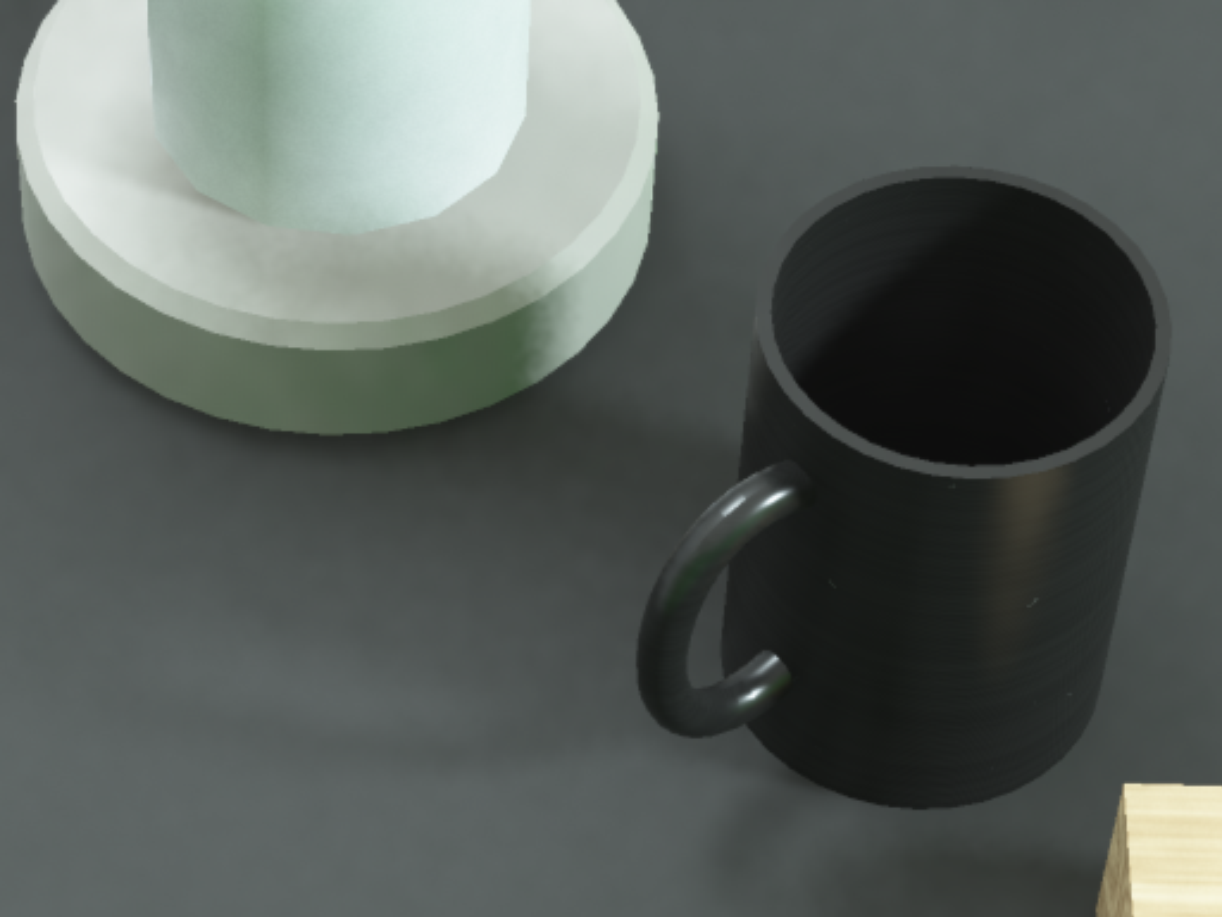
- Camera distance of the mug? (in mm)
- 935 millimeters
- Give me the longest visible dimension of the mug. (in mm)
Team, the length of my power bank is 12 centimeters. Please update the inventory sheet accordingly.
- 129 millimeters
